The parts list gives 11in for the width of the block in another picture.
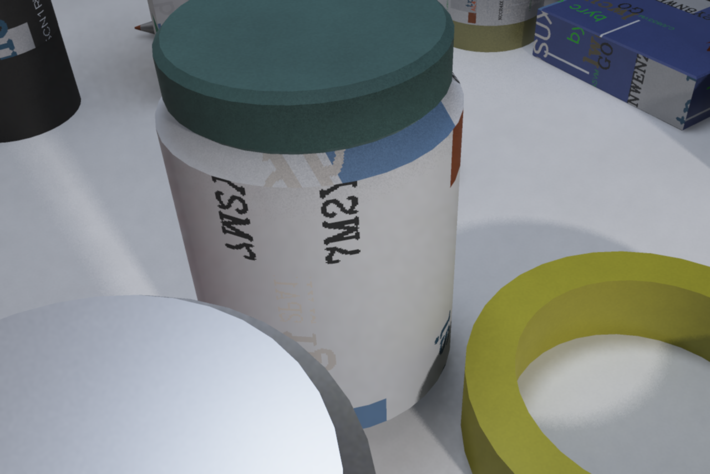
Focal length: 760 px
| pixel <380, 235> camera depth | 6.8in. |
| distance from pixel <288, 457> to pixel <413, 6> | 4.9in. |
